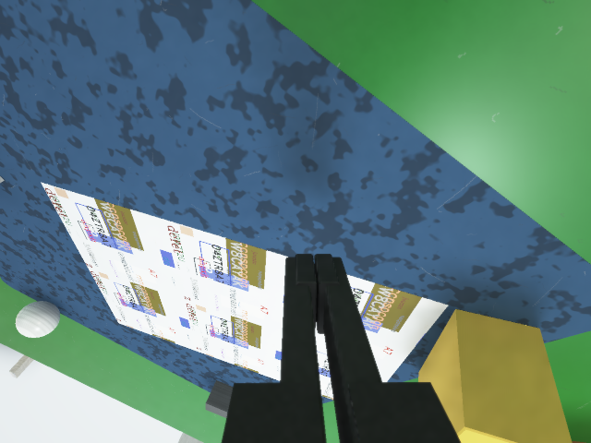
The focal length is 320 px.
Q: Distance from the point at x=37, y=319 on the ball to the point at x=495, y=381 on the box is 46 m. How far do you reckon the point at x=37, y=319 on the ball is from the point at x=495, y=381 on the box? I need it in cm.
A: That 46 m doesn't fit this picture. I'd estimate 46 cm.
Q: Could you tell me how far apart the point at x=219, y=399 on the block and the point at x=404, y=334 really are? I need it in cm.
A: 28 cm
